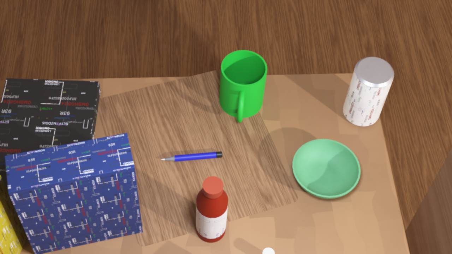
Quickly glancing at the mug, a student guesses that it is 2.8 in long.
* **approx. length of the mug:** 5 in
